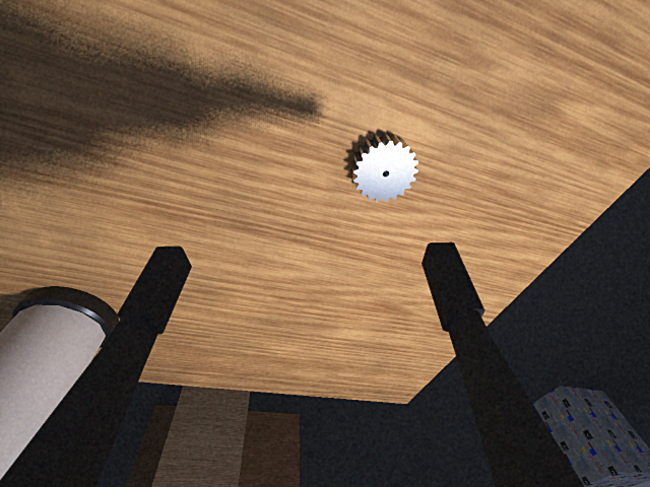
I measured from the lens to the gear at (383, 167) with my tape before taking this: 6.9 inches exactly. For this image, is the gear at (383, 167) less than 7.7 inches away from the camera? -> yes
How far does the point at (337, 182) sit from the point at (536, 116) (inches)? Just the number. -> 4.9
